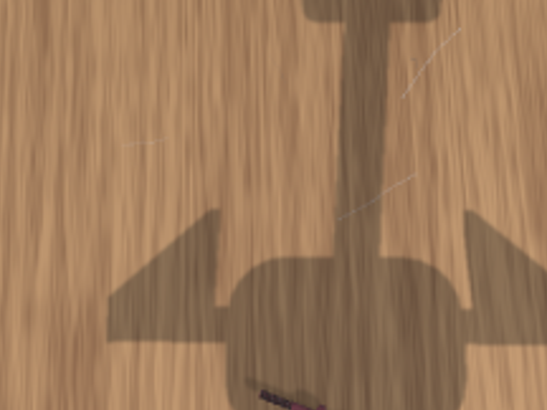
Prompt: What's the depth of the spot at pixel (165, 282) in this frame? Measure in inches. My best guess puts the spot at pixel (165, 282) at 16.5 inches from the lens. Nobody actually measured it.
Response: 16.6

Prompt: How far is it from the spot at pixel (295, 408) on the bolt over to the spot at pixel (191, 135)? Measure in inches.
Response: 4.8

